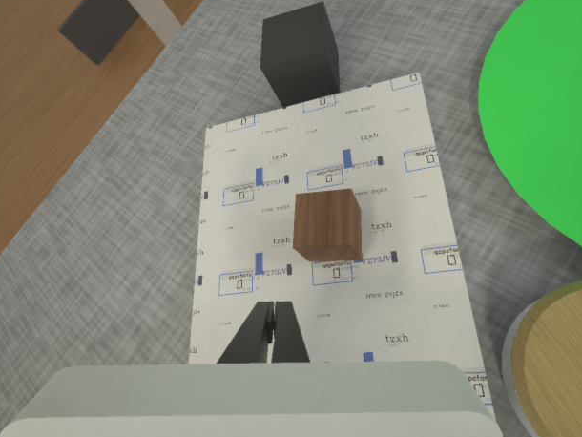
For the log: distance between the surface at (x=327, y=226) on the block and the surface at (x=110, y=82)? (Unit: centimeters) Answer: 223.1 cm.
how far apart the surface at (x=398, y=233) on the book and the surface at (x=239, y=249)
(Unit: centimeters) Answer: 10 cm.
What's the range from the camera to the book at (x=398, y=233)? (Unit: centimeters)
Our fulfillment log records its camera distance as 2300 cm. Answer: That 2300 cm doesn't fit this picture. I'd estimate 20.7 cm.
